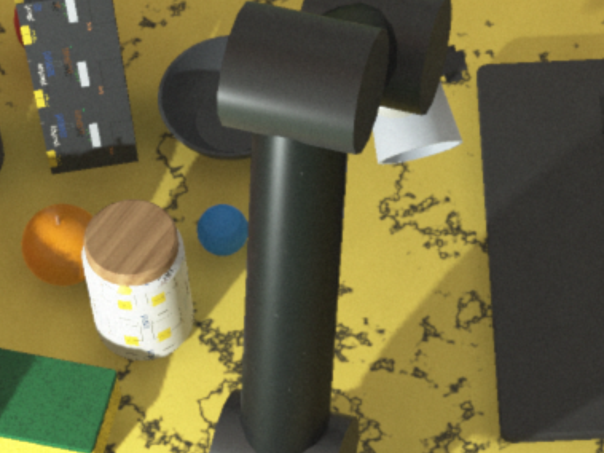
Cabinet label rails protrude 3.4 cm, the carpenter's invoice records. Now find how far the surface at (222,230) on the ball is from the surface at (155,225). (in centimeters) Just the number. 10
